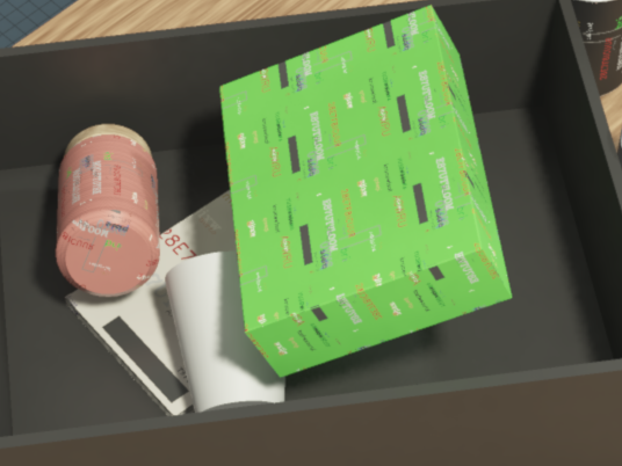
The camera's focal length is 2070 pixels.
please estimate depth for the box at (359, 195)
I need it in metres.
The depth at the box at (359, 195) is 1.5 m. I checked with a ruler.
The camera is separated from the box at (359, 195) by 1.5 m.
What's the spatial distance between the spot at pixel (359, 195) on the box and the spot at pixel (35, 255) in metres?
Going straight from the spot at pixel (359, 195) on the box to the spot at pixel (35, 255) covers 0.34 m.
